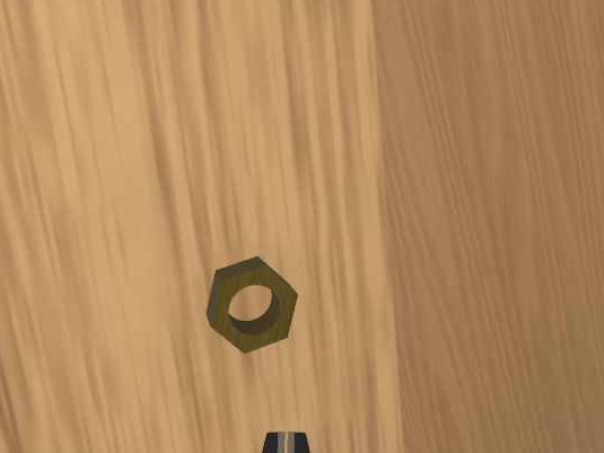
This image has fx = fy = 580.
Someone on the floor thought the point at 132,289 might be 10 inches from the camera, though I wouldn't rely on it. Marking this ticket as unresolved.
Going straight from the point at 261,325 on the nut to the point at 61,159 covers 3.2 inches.
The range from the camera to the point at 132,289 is 7.3 inches.
